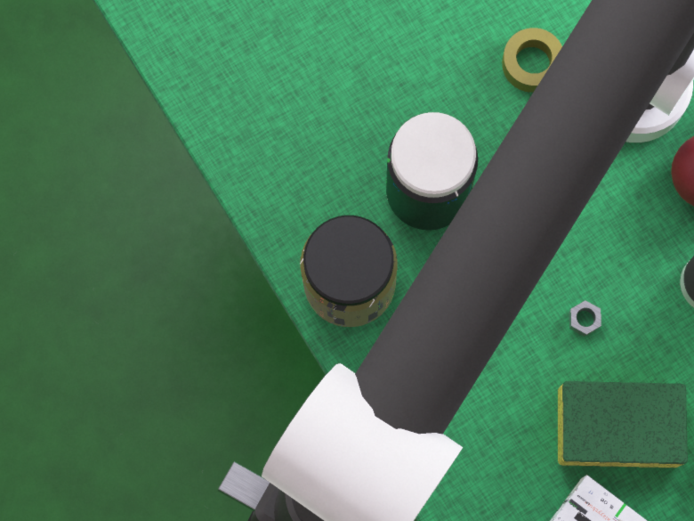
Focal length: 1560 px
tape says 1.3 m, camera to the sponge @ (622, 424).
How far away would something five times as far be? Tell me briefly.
That comes to 6.5 m.

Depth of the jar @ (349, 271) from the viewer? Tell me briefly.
That's 1.27 m.

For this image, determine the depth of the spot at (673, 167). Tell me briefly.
Depth: 1.35 m.

